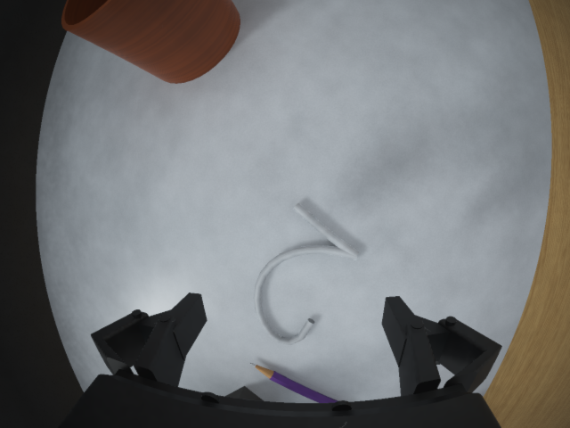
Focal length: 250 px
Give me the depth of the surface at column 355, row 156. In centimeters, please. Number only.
14.7
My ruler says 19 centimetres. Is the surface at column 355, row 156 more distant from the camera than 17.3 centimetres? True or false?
True
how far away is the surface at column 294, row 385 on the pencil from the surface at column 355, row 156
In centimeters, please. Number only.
22.7
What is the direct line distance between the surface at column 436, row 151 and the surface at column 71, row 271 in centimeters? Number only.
48
